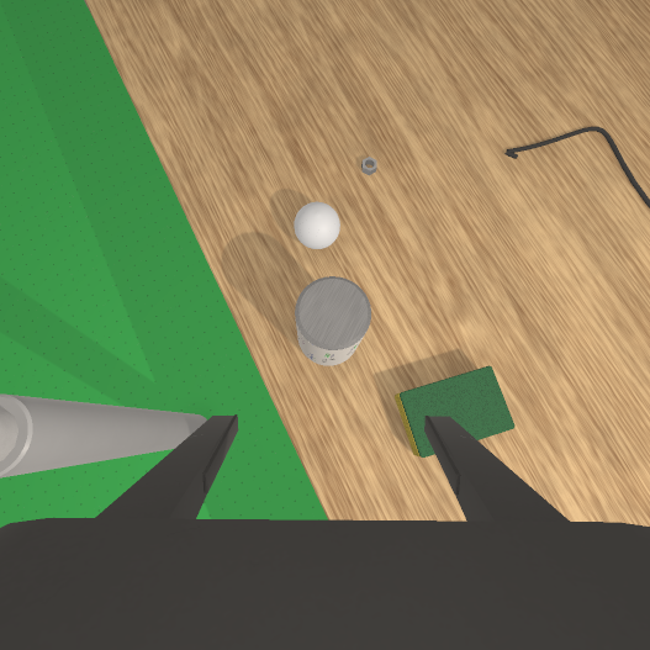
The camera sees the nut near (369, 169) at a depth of 0.54 m.
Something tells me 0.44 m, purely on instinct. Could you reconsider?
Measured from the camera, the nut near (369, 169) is 0.54 m away.
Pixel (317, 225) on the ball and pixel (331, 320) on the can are 0.14 m apart.
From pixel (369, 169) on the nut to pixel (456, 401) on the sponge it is 0.32 m.
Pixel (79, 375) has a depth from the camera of 1.22 m.
